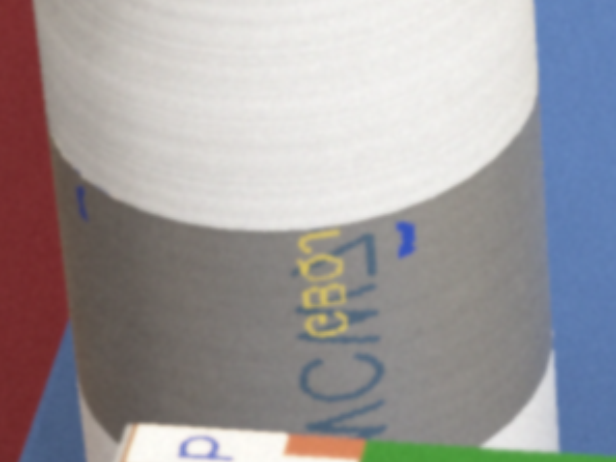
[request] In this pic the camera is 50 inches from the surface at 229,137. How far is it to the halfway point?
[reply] That would be 25 inches.
